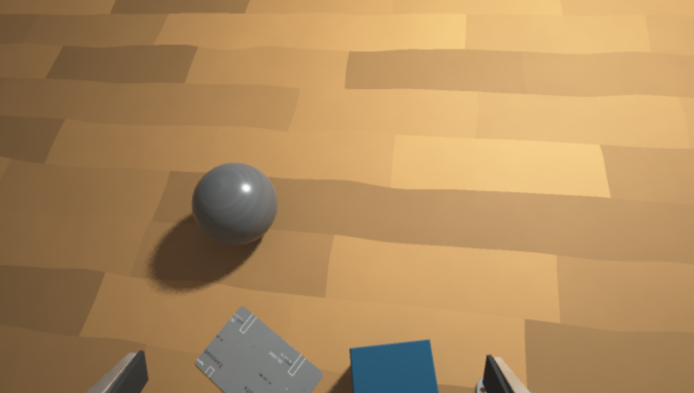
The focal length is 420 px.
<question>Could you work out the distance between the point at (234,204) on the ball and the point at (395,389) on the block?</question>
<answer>approximately 0.167 metres</answer>
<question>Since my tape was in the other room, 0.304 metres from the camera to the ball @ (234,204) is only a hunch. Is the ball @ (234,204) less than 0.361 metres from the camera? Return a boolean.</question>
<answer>true</answer>
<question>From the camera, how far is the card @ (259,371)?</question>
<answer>approximately 0.31 metres</answer>
